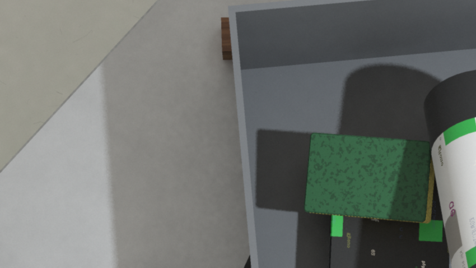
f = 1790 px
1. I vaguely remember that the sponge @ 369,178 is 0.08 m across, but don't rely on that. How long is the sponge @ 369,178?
0.09 m.
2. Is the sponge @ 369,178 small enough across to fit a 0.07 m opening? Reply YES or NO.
YES.
